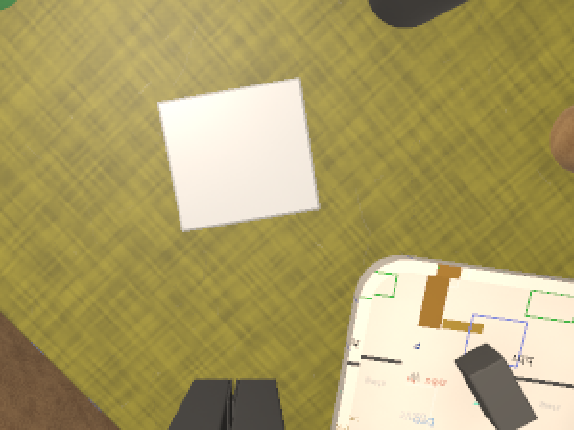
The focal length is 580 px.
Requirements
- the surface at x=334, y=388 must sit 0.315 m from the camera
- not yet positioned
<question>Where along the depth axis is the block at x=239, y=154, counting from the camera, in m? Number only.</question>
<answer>0.267</answer>
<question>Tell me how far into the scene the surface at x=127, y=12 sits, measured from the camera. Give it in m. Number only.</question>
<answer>0.353</answer>
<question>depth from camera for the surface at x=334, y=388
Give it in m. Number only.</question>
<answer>0.373</answer>
